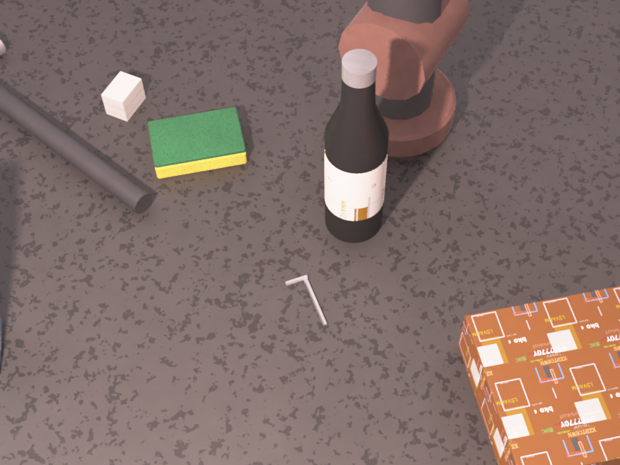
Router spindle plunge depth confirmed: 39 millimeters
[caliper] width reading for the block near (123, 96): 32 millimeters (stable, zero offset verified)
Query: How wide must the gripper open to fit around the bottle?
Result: 45 millimeters wide.
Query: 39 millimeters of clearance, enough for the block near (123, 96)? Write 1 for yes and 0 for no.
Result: 1
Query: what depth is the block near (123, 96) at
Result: 813 millimeters.
